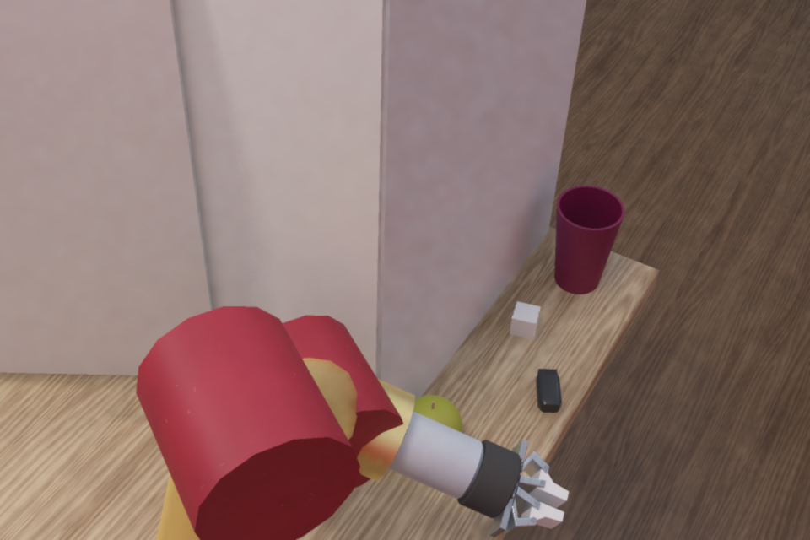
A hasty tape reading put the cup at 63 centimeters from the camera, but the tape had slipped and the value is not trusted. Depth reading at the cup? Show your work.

True size ≈ 6.5 cm
Edges: (556, 239), (614, 241)
Size in pixels = √((614 − 556)² + (241 − 239)²) = 58 px
Focal length ≈ 1120 px
Depth = focal length × true size ÷ size in pixels = 1120 × 6.5 ÷ 58 = 125.5 cm
